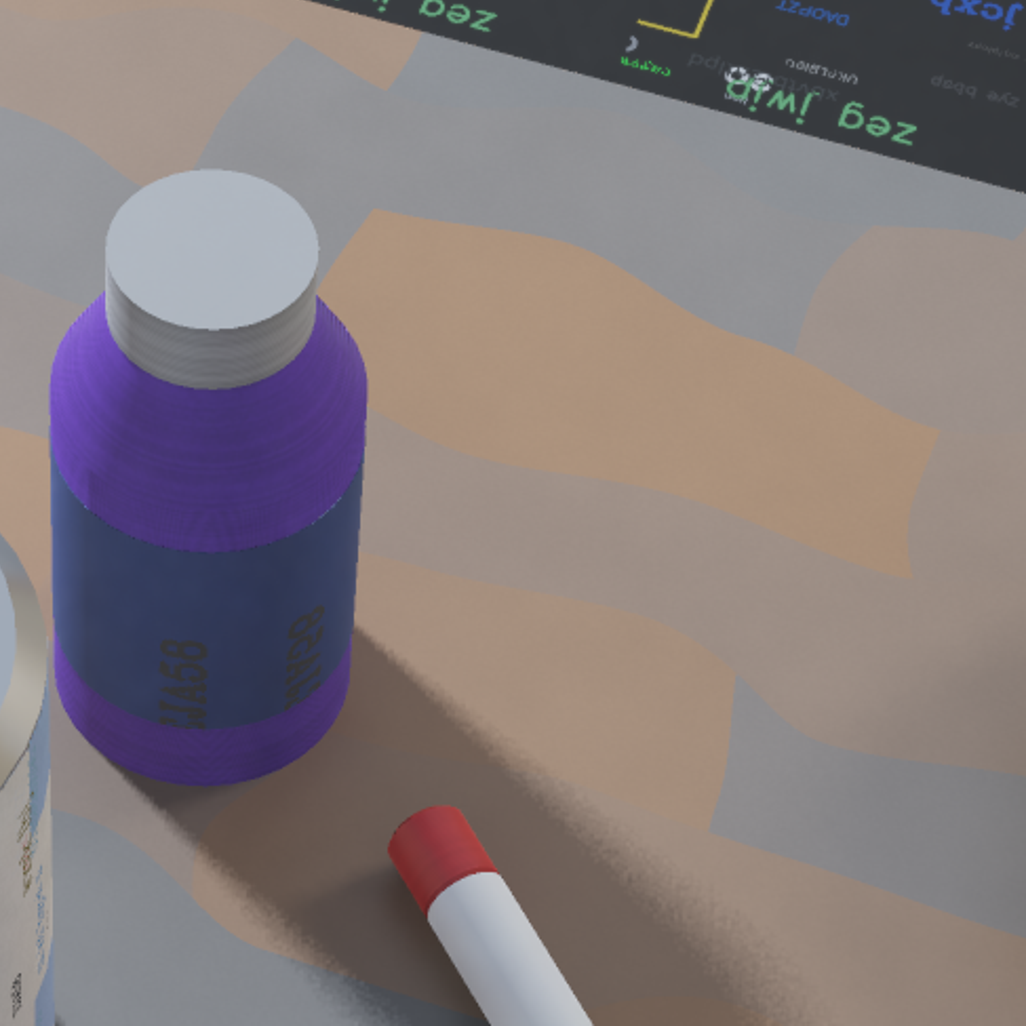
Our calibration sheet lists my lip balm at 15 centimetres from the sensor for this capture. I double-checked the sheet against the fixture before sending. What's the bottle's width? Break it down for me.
Distance from the camera ≈ 69.8 cm
Edges: (51, 477), (361, 477)
Size in pixels = 361 - 51 = 310 px
Focal length ≈ 4800 px
True size = distance from the camera × size in pixels / focal length = 69.8 × 310 / 4800 = 4.5 cm
